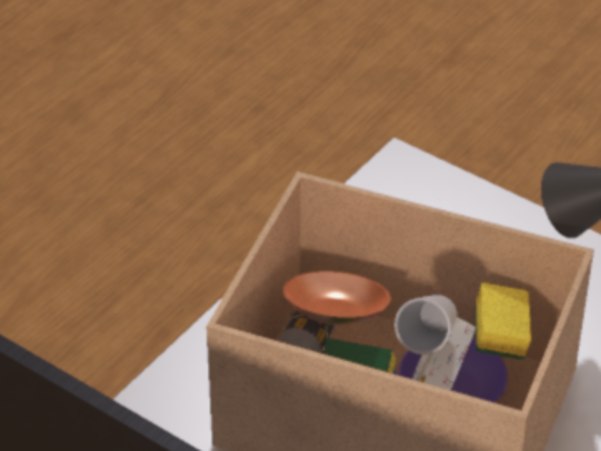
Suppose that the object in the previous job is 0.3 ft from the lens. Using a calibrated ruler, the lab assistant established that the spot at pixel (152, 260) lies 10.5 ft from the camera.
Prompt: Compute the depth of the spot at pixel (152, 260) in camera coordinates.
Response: 10.5 ft

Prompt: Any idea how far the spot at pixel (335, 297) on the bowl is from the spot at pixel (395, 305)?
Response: 0.4 ft

